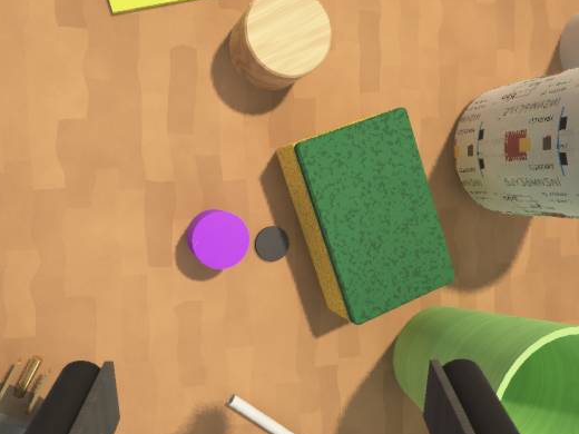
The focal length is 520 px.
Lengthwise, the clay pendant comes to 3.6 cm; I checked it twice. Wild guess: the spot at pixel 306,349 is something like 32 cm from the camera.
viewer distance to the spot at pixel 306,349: 28 cm
